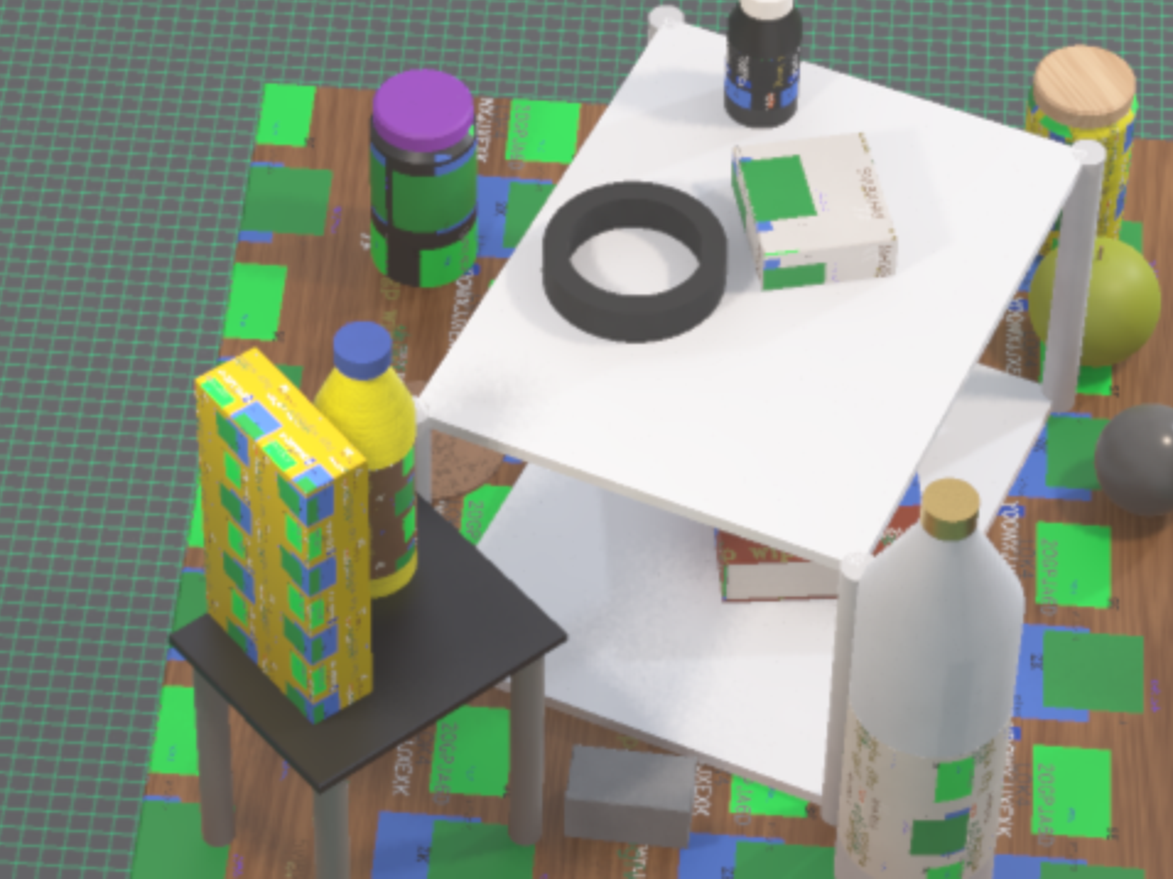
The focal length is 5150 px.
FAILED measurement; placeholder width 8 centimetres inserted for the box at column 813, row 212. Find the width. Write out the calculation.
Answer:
Depth: about 288.8 cm
Endpoints: (741, 220), (885, 202)
Size in the image = sqrt((885 - 741)^2 + (220 - 202)^2) = 145 px
Real size = depth * size in the image / focal length = 288.8 * 145 / 5150 = 8.1 cm
